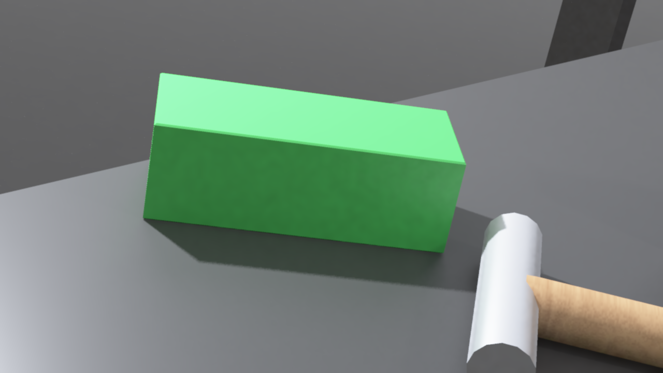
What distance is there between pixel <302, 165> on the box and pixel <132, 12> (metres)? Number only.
2.297

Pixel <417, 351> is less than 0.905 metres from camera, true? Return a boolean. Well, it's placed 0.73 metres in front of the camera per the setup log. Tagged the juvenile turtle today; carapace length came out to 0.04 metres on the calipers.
true

